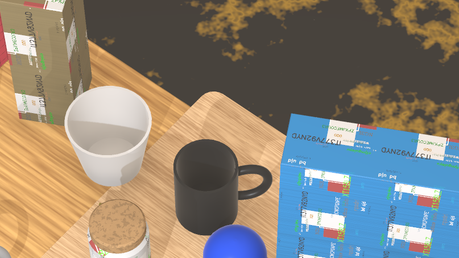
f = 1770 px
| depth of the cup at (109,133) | 192 cm |
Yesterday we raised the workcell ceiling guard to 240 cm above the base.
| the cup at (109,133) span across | 9 cm |
